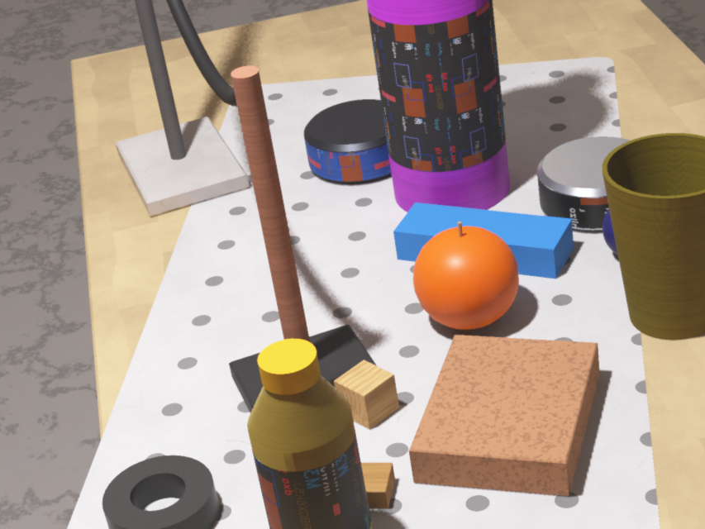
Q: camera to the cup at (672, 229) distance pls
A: 880 millimetres
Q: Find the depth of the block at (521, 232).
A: 1022 millimetres
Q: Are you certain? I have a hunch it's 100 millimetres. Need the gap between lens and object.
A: 1022 millimetres
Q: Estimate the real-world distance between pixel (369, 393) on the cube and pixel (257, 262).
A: 223 millimetres
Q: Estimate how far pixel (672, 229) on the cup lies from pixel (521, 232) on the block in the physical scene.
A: 160 millimetres
